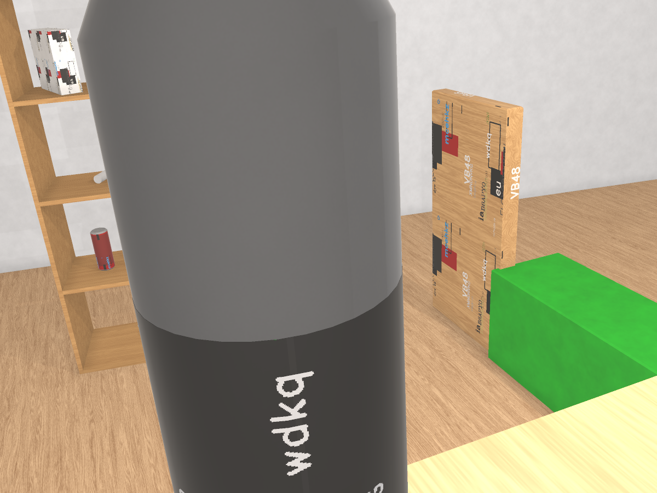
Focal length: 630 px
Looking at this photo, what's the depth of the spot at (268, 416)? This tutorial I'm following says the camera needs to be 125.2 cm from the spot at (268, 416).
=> I'd estimate 17.9 cm.
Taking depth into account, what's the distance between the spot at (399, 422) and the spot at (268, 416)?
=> Somewhere around 5.4 cm.
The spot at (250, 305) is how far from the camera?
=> The spot at (250, 305) sits about 16.5 cm away.
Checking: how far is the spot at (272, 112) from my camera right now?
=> The depth is 14.7 cm.
